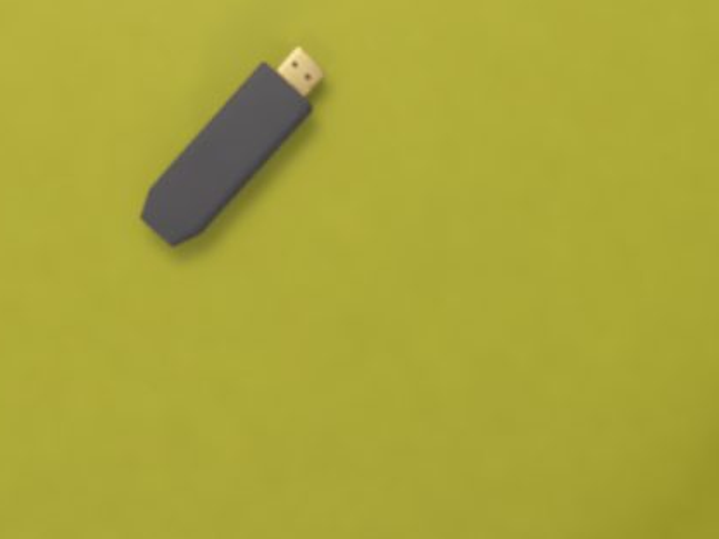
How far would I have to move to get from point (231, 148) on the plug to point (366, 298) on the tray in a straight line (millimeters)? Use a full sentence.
The 3D distance between point (231, 148) on the plug and point (366, 298) on the tray comes to 44 millimetres.
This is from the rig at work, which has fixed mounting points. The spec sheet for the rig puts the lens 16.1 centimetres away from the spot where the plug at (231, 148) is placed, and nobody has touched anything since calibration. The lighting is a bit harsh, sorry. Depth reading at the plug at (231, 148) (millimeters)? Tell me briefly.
The depth at the plug at (231, 148) is 161 millimetres.
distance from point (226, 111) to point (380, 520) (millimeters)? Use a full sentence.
In the real scene, point (226, 111) and point (380, 520) are separated by 98 millimetres, point to point.
